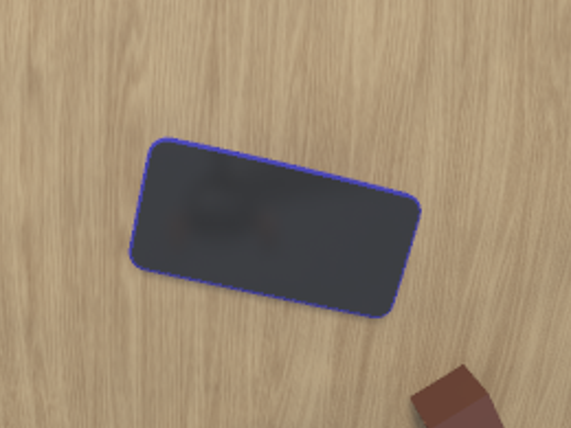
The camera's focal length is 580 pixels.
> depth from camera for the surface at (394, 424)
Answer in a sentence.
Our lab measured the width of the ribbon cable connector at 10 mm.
Relative to the camera, the surface at (394, 424) sits at a depth of 361 mm.
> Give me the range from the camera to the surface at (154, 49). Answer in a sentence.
Along the camera's viewing axis, the surface at (154, 49) is 302 mm out.
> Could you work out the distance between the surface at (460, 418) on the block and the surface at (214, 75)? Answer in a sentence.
A string stretched from the surface at (460, 418) on the block to the surface at (214, 75) would measure 241 mm.
